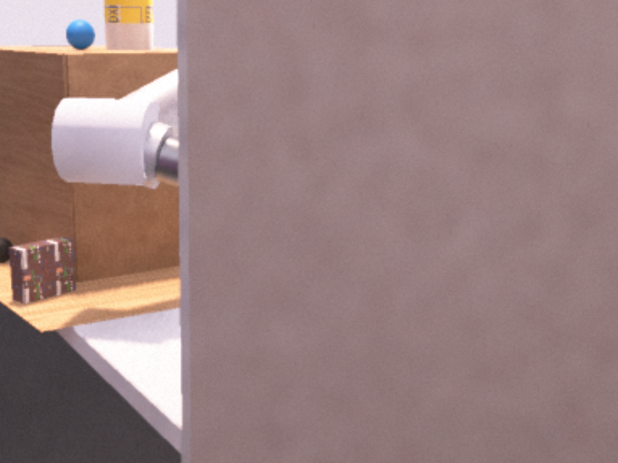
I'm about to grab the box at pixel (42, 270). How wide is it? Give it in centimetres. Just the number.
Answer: 9
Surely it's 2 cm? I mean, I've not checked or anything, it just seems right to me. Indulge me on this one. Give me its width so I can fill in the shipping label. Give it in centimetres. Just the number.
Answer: 9
